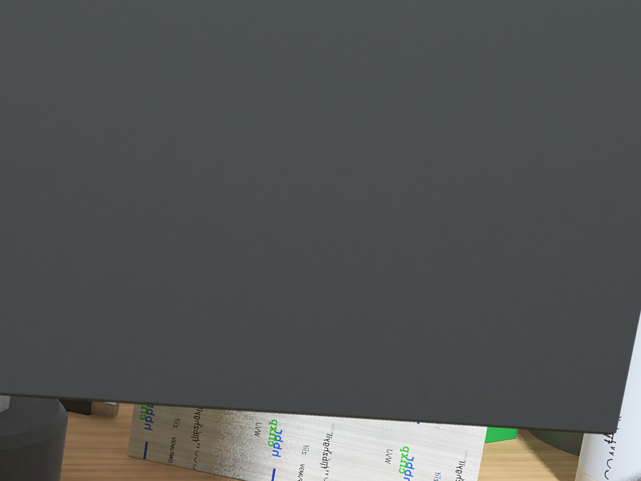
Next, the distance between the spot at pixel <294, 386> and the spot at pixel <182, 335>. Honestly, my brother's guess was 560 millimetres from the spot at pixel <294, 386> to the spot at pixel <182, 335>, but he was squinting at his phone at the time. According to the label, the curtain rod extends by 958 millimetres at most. 31 millimetres
